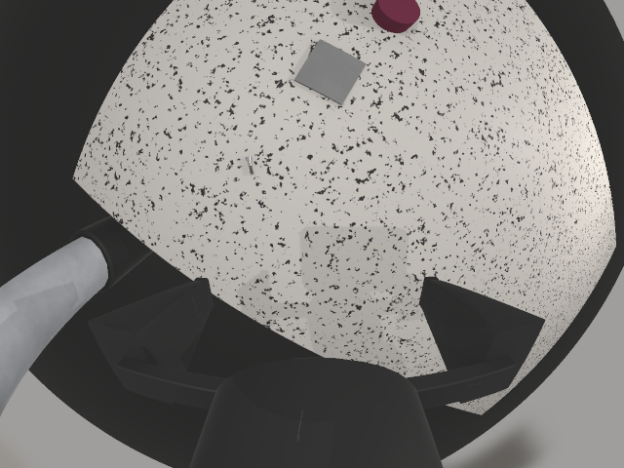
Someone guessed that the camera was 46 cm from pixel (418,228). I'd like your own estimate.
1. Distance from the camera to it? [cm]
27 cm.
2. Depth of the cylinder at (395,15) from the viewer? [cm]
17 cm.
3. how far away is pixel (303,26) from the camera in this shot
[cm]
19.3 cm.
